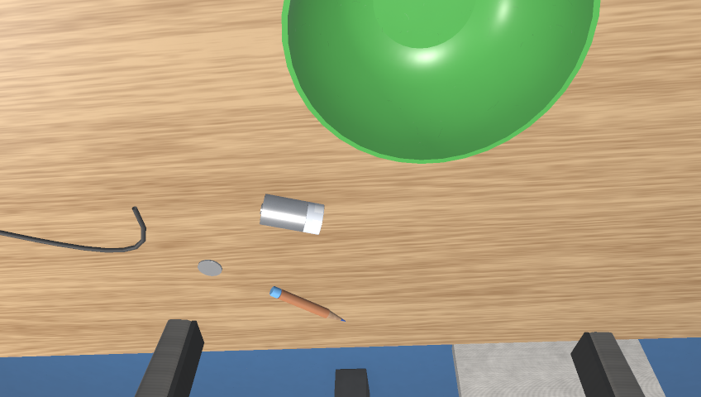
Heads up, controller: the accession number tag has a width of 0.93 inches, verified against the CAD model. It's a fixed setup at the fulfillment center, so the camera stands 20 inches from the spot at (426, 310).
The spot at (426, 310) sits 20 inches from the camera.
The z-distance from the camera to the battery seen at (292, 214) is 15 inches.
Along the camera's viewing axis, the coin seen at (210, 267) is 18.2 inches out.
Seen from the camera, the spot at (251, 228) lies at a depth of 16.7 inches.
